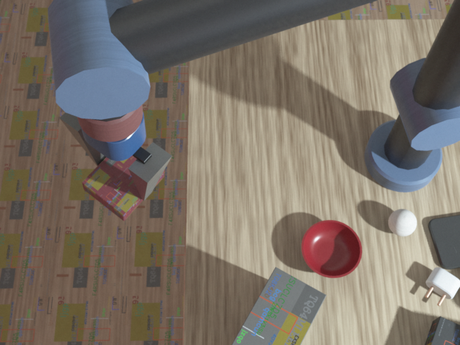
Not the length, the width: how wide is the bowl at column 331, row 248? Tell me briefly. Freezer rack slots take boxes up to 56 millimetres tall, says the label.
I'd put it at 85 millimetres.
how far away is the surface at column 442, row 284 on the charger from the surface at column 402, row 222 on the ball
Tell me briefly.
They're about 99 millimetres apart.
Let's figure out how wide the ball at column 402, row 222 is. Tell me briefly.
Around 39 millimetres across.
